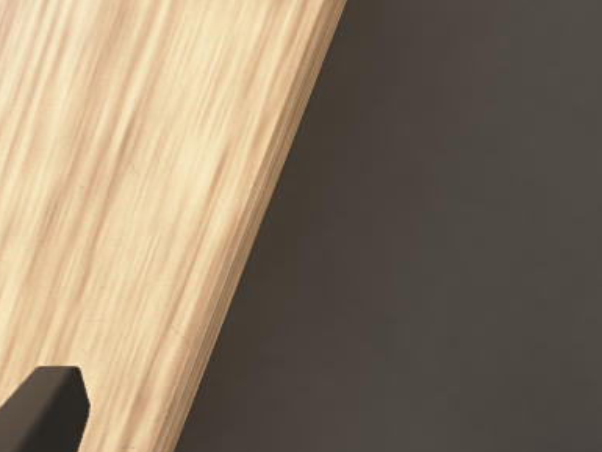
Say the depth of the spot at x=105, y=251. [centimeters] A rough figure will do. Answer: 22 centimetres
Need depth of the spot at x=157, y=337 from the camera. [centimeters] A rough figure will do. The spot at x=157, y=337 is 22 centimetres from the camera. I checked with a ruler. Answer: 22 centimetres
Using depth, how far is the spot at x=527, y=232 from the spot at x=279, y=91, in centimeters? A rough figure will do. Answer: 67 centimetres
